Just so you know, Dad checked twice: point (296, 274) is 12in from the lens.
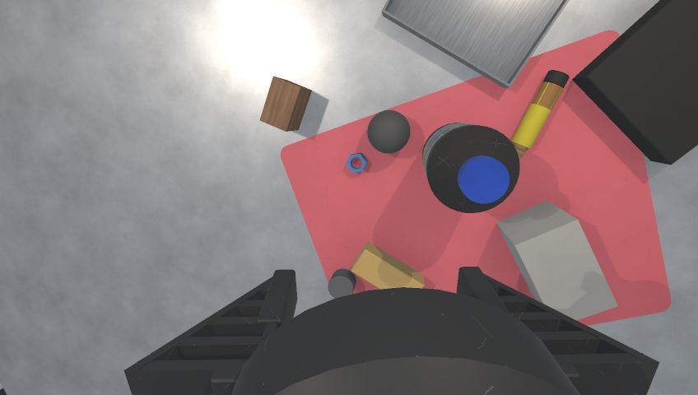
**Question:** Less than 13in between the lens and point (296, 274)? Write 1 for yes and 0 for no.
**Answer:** 1

